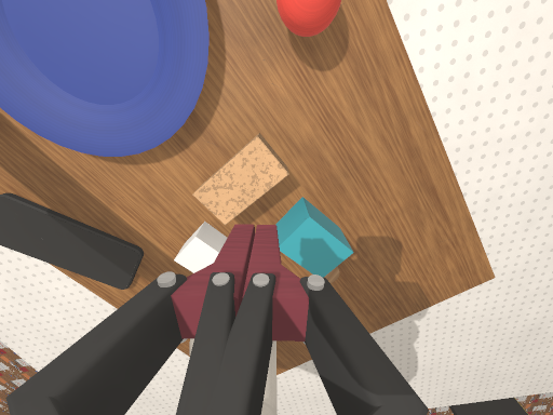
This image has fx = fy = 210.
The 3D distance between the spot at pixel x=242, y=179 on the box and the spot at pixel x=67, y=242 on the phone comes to 0.211 m.
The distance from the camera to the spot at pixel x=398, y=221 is 0.235 m.
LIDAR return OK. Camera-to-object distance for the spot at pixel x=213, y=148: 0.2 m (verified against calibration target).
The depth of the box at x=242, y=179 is 0.184 m.
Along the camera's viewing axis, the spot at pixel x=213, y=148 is 0.2 m out.
